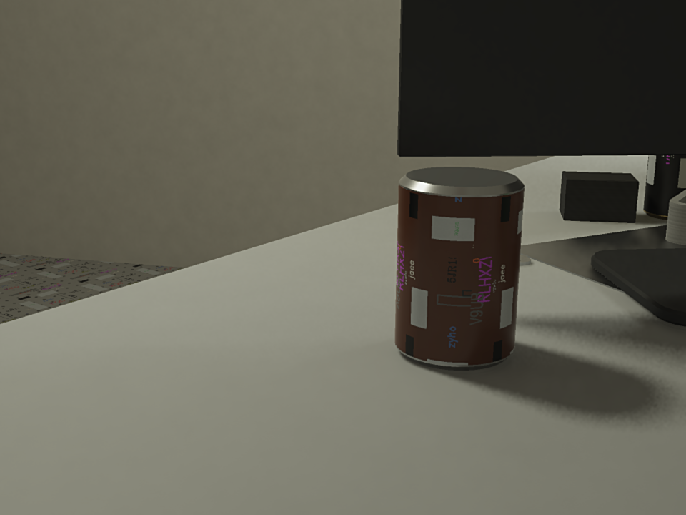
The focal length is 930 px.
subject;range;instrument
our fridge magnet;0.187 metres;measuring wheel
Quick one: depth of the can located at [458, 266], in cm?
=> ~52.5 cm
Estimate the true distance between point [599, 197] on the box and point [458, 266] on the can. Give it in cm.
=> ~43.7 cm
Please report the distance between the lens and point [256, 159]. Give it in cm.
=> ~362.2 cm
